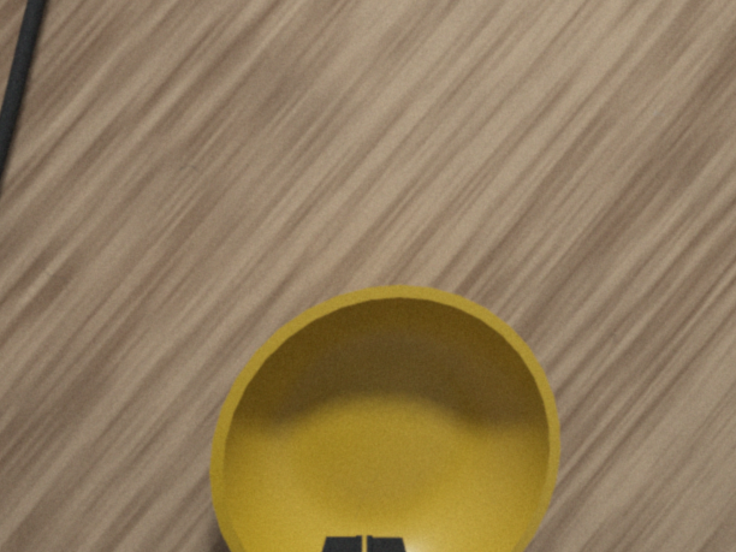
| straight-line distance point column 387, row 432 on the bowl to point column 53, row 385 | 87 mm |
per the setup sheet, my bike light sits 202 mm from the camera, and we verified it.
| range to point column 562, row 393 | 190 mm |
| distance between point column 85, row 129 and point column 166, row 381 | 66 mm |
